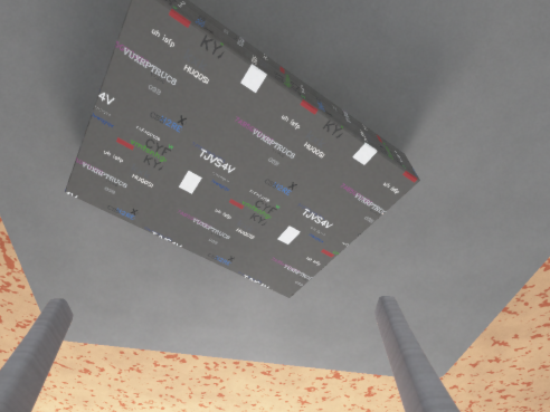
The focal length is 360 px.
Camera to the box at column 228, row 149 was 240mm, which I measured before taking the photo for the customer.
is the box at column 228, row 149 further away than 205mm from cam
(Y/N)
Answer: Y
